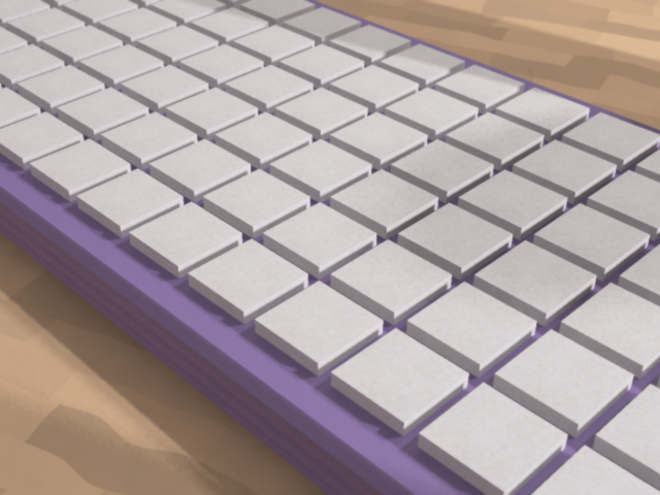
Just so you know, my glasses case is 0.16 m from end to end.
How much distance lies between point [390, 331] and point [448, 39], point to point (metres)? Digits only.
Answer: 0.163
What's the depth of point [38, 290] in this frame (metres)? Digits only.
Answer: 0.204
